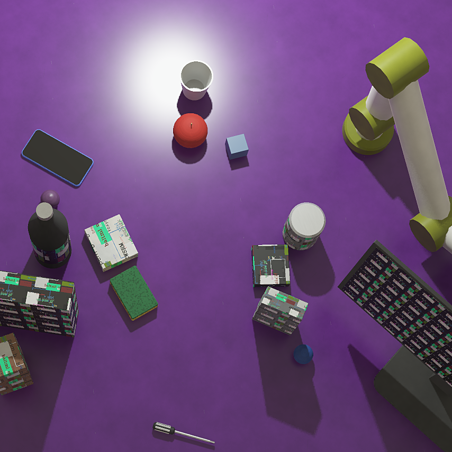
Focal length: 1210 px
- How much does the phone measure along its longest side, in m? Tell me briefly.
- Maybe 0.14 metres.
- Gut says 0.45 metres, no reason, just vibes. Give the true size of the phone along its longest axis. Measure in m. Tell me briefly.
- It's 0.14 metres long.
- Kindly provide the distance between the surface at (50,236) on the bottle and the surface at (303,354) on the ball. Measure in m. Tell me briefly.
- About 0.56 metres apart.
